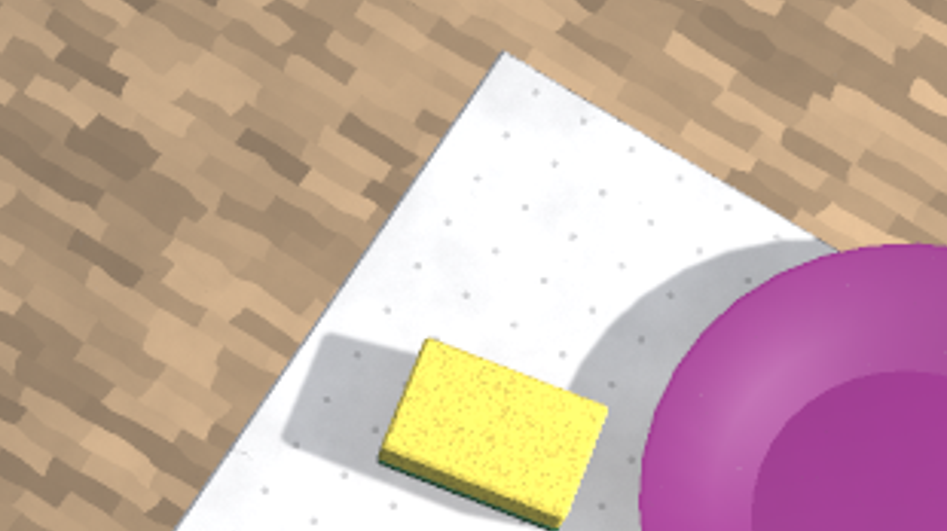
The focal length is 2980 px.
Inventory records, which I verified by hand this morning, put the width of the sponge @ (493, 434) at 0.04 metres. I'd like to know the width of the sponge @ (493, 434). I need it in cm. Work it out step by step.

Real size = 4.0 cm (given)
There's nothing to calculate: the width is 4.0 cm.
